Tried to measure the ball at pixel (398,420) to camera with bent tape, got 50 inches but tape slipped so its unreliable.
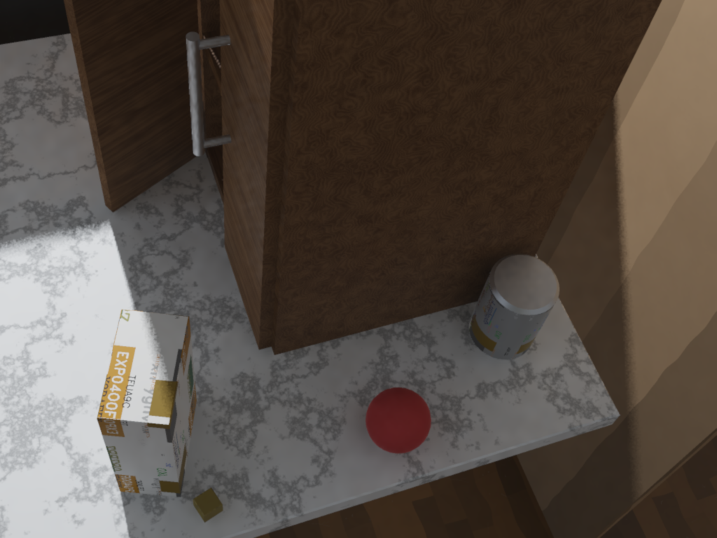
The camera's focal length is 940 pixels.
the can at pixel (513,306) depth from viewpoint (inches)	37
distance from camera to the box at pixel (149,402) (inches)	31
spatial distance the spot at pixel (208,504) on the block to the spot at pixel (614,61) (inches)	22
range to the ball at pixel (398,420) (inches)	36
